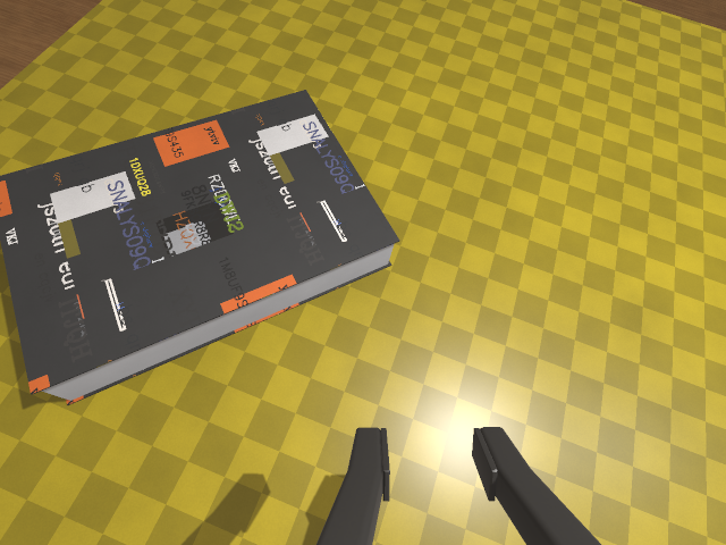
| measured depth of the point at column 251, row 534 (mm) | 195 |
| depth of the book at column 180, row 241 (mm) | 223 |
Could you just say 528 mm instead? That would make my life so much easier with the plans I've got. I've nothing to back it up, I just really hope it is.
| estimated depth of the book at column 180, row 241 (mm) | 223 |
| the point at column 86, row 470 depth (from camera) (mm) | 200 |
